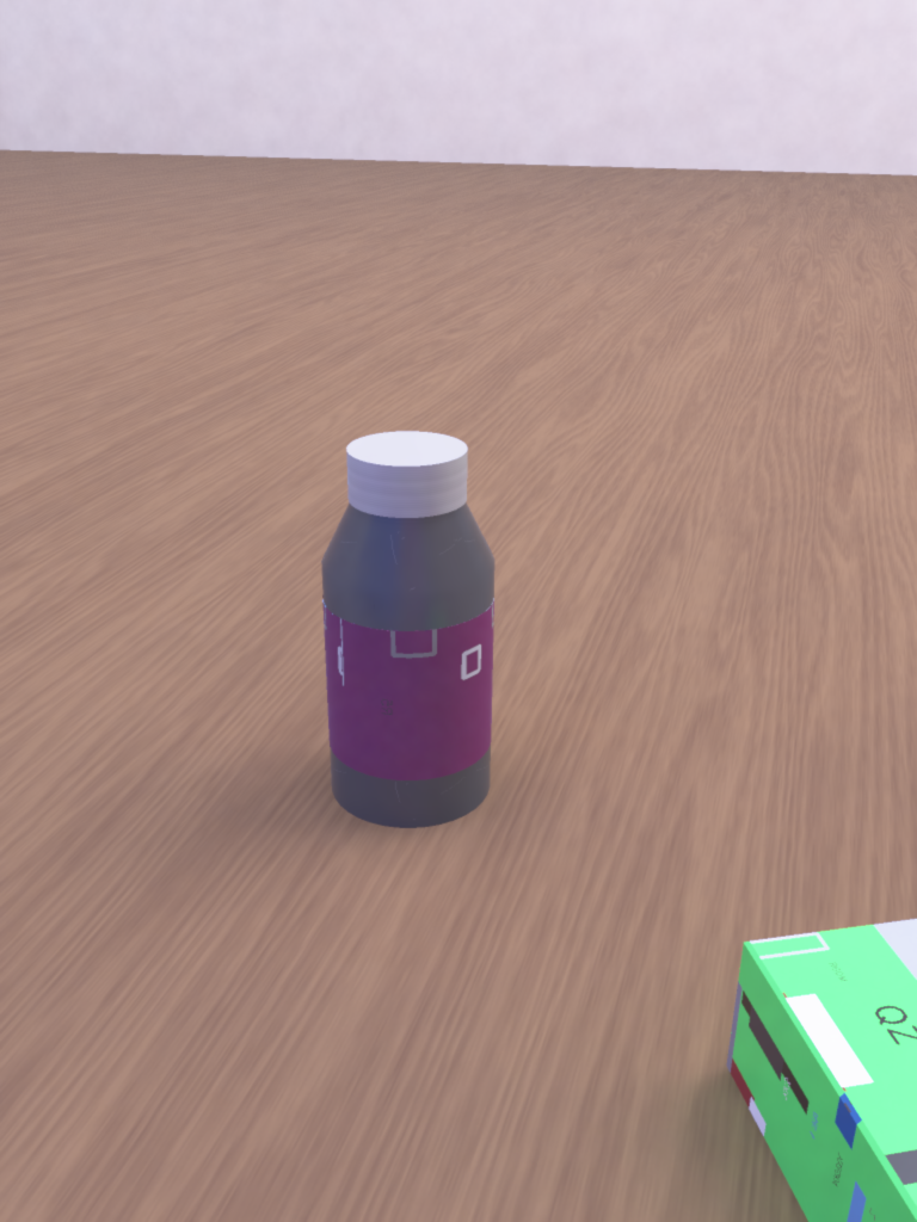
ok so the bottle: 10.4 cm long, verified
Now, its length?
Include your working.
True size = 10.4 cm (from the question)
Answer: 10.4 cm
